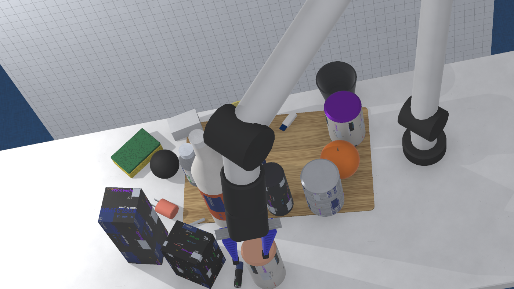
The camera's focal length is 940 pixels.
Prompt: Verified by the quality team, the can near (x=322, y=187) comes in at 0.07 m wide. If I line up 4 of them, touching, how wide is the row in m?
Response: 0.28 m.

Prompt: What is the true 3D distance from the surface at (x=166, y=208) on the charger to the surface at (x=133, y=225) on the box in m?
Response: 0.19 m.

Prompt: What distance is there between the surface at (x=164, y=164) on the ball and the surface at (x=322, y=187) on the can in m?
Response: 0.34 m.

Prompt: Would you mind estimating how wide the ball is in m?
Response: 0.06 m.

